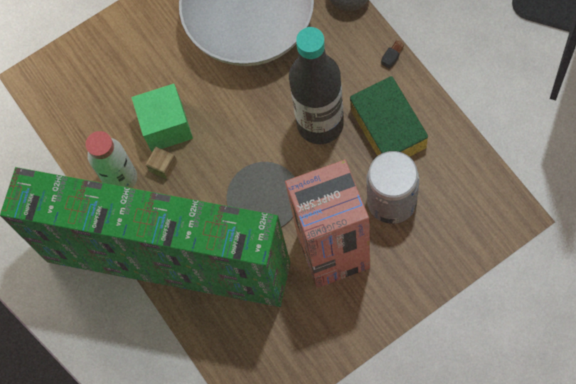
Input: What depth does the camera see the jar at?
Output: 1.29 metres
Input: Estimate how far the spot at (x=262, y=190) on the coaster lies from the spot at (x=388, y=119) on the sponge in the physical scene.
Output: 0.18 metres
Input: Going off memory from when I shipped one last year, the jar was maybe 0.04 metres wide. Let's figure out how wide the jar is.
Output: 0.06 metres
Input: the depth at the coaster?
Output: 1.39 metres
